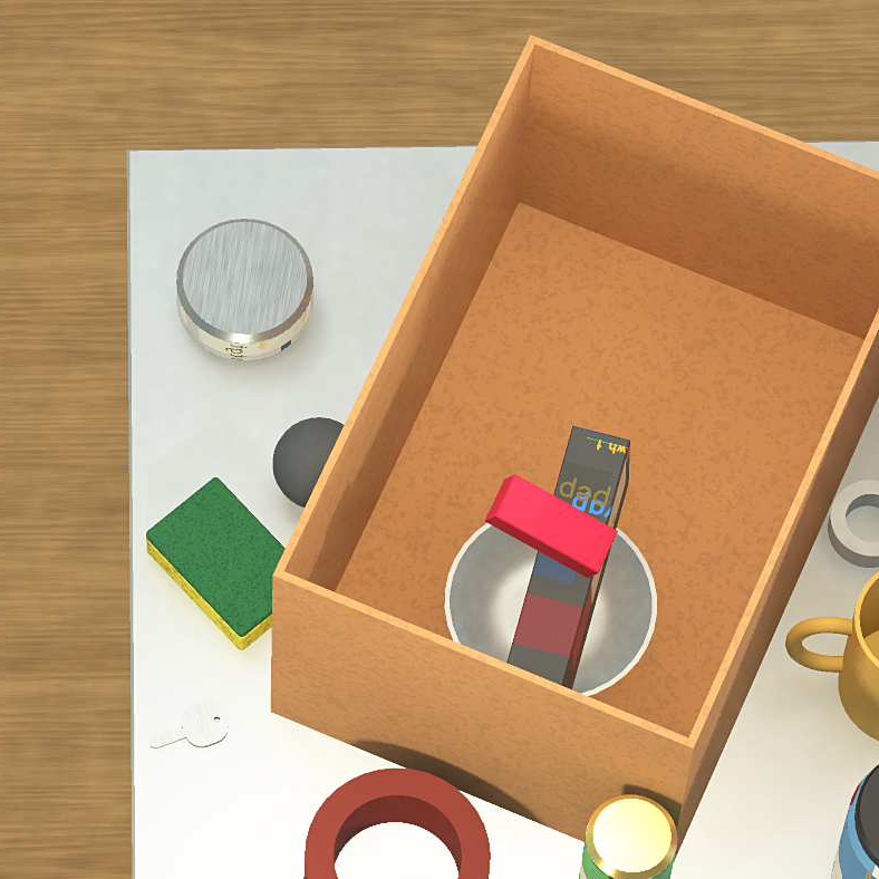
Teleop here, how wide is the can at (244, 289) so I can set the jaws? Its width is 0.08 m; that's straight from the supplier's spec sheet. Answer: 0.08 m
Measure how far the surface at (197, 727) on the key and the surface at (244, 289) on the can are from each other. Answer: 0.27 m
